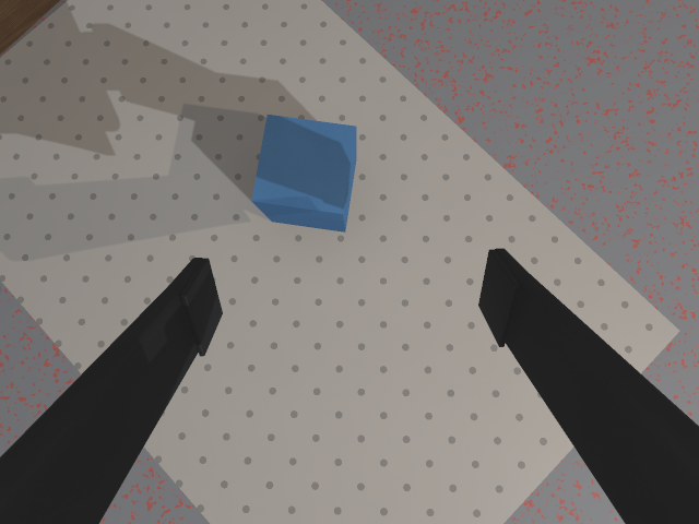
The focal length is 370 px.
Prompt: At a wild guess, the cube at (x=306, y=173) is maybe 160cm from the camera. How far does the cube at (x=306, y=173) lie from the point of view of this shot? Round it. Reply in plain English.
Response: I'd estimate 18cm.

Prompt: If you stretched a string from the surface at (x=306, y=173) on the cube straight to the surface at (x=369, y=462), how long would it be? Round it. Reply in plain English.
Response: About 16cm.

